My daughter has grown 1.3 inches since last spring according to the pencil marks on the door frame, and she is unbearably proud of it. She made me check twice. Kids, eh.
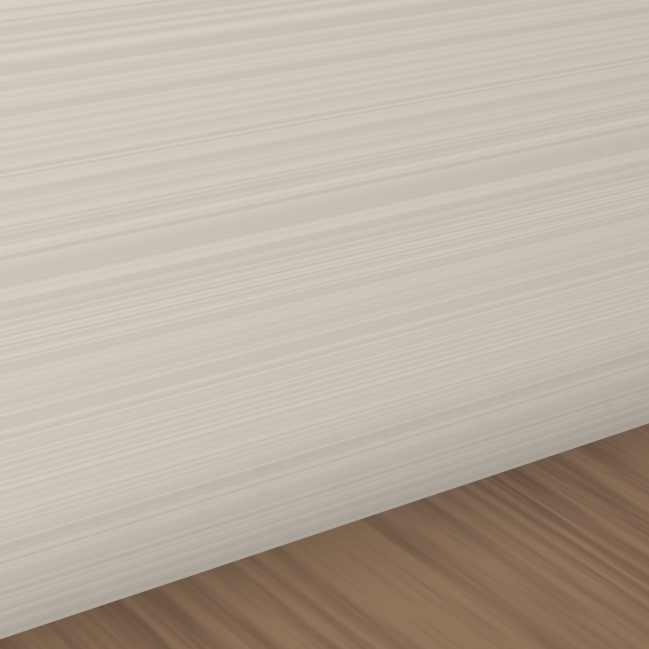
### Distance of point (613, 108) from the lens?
20.6 inches

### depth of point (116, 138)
16.8 inches

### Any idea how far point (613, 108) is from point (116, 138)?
6 inches

